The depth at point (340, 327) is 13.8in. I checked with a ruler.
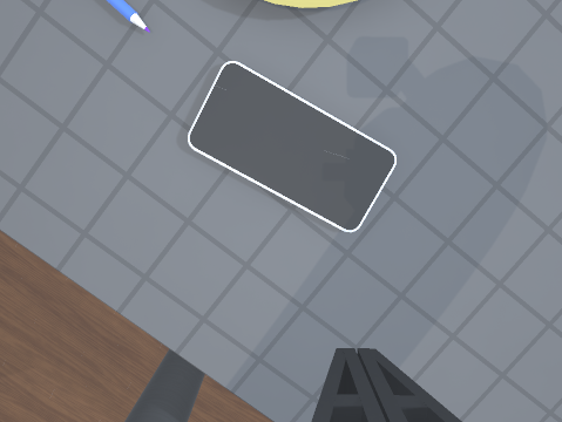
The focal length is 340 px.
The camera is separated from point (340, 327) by 13.8in.
